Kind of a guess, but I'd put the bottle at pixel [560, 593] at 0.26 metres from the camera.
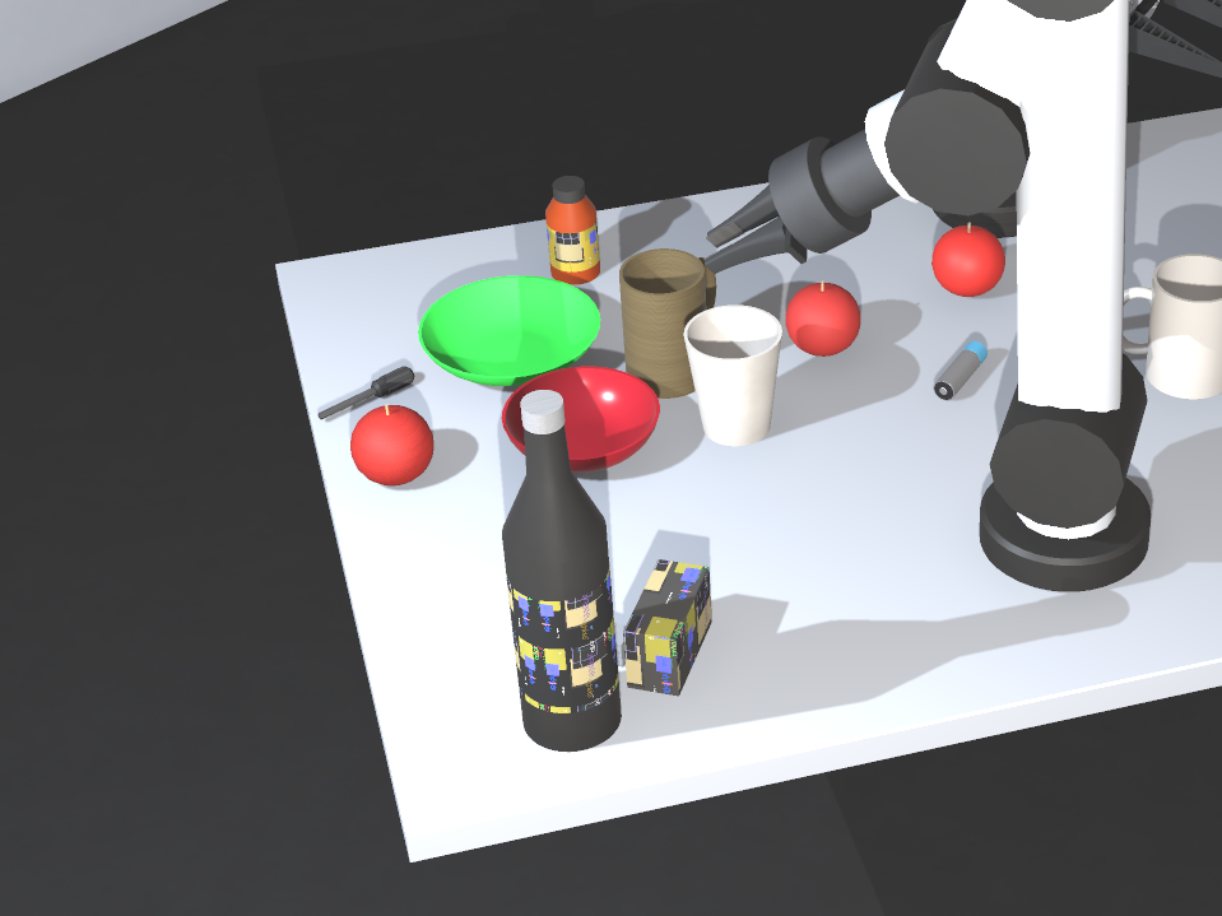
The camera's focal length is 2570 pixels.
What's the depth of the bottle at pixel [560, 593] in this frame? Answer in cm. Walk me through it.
True size ≈ 7.4 cm
Edges: (506, 575), (608, 566)
Apparent size = √((608 - 506)² + (575 - 566)²) = 102 px
Distance from the camera = focal length × true size / apparent size = 2570 × 7.4 / 102 = 186.5 cm
